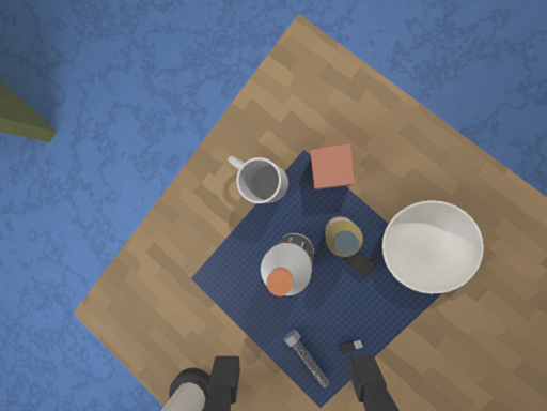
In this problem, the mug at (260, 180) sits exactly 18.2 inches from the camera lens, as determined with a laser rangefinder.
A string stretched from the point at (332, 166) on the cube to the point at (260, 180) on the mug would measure 5.1 inches.
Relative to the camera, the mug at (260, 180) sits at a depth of 18.2 inches.
